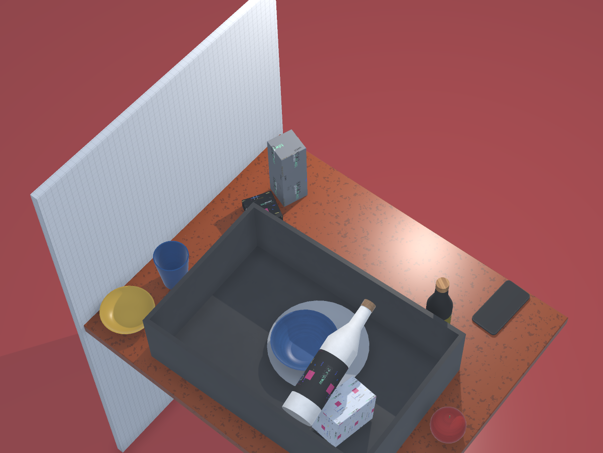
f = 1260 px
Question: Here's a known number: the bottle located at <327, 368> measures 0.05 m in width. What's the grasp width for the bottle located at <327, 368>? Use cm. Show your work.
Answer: Actual span ≈ 5.0 cm (from the question)
There's nothing to calculate: the width is 5.0 cm.
